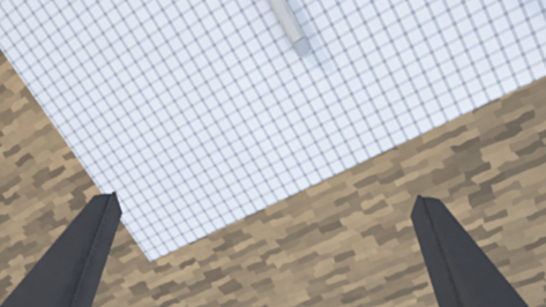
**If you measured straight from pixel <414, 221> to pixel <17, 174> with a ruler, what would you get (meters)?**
Approx. 1.41 m.

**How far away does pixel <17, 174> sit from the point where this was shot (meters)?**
Approx. 1.272 m.

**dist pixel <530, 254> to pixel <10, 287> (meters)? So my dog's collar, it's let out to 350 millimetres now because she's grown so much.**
Approx. 1.603 m.

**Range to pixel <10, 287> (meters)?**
Approx. 1.42 m.

